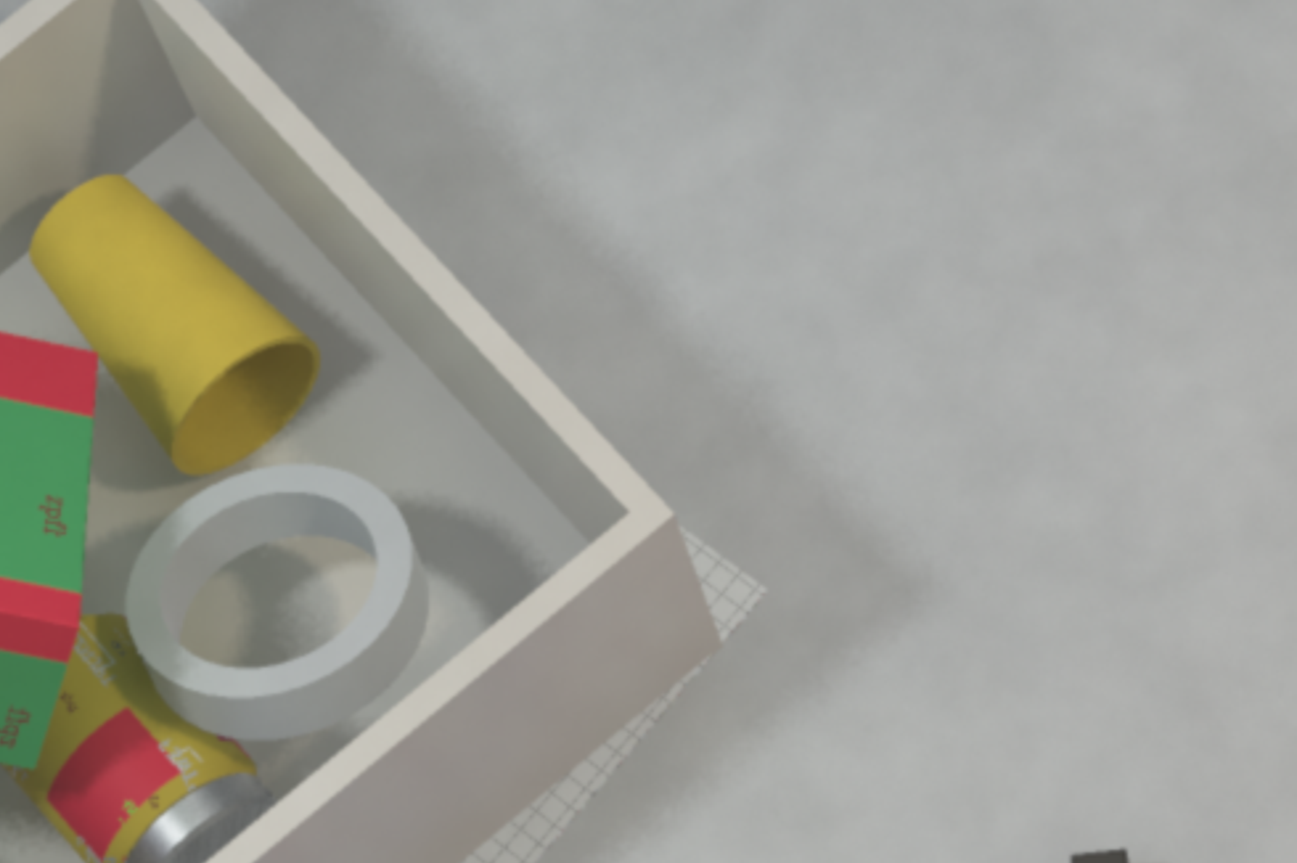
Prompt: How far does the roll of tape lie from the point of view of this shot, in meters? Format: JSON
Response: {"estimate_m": 1.94}

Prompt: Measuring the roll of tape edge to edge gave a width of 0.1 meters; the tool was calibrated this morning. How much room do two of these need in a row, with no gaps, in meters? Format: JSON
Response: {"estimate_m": 0.2}

